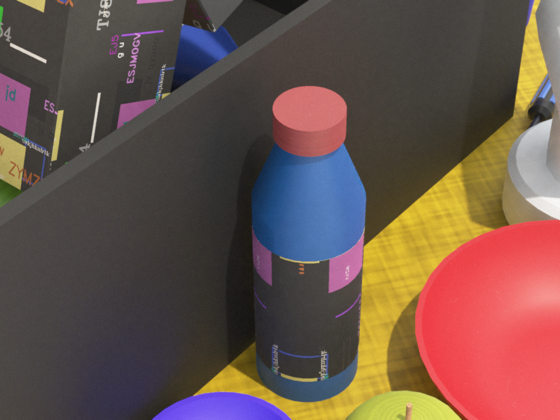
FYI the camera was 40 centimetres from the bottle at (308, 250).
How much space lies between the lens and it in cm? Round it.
40 centimetres
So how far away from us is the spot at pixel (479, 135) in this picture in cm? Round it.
55 centimetres
